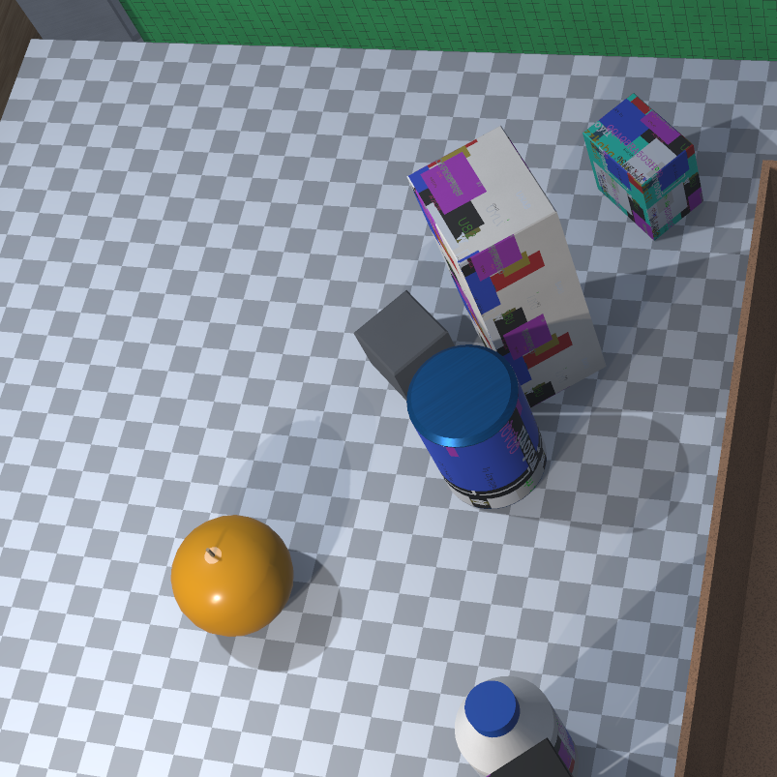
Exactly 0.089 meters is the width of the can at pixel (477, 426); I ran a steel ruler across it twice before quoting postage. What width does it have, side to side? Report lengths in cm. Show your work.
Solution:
Real size ≈ 8.9 cm (your figure)
Answer: 8.9 cm
